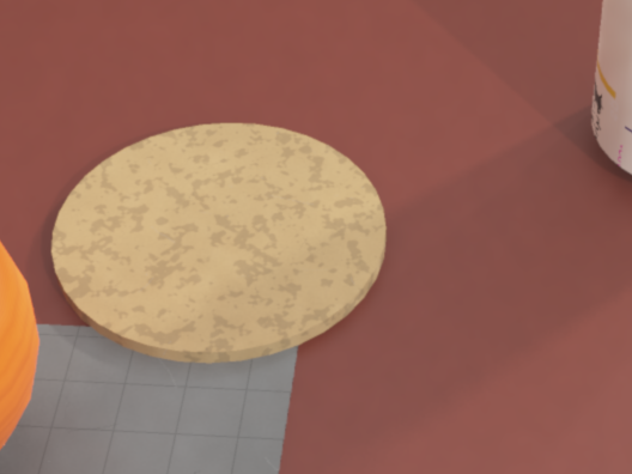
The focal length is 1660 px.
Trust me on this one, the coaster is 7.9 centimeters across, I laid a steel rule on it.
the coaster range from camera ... 39.4 centimeters.
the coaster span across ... 7.9 centimeters.
